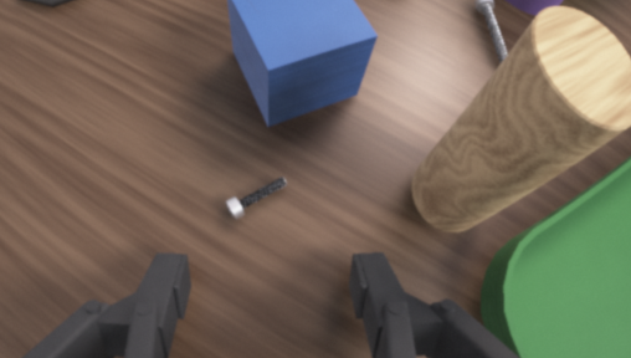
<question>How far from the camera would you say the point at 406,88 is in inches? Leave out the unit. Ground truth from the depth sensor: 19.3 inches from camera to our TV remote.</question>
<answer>7</answer>
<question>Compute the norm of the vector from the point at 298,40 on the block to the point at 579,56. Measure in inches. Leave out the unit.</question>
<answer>3.3</answer>
